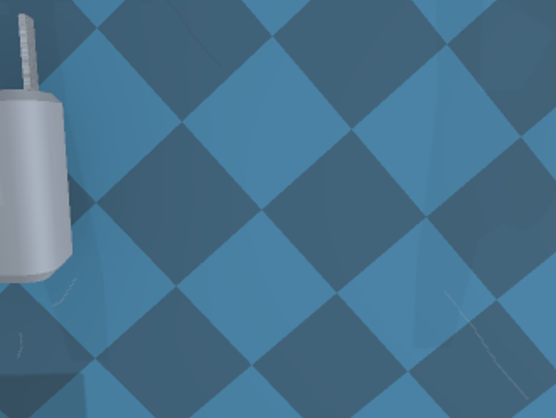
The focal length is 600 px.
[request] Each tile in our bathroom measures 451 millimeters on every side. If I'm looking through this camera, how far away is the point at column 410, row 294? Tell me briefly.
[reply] Somewhere near 163 millimeters.
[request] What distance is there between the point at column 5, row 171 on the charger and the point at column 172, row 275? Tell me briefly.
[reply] My estimate is 52 millimeters.
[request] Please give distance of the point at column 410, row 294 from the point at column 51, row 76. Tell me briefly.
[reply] Approximately 108 millimeters.
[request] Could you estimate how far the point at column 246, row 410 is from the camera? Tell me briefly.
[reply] Looks like 162 millimeters.
